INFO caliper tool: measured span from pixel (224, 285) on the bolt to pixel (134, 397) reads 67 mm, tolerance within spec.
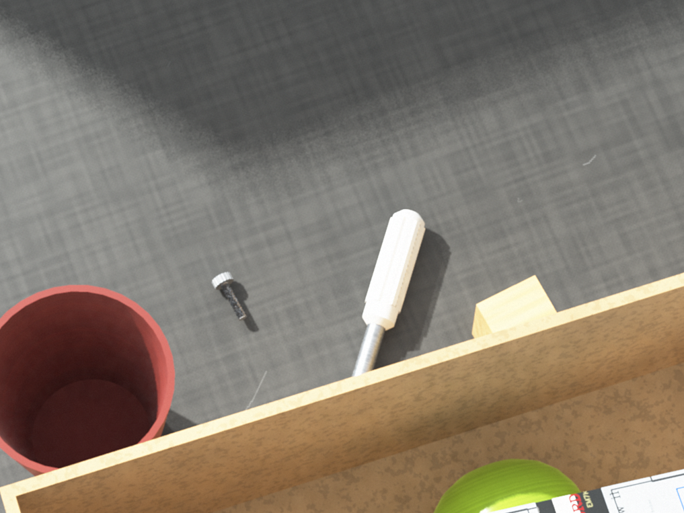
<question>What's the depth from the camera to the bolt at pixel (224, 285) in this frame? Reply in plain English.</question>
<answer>It's 1217 mm away.</answer>
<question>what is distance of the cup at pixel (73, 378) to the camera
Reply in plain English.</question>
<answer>It's 1199 mm away.</answer>
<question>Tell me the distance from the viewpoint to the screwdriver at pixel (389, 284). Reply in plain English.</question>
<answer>The camera is 1208 mm from the screwdriver at pixel (389, 284).</answer>
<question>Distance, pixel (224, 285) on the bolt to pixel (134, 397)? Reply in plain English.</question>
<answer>The stated value is 67 mm.</answer>
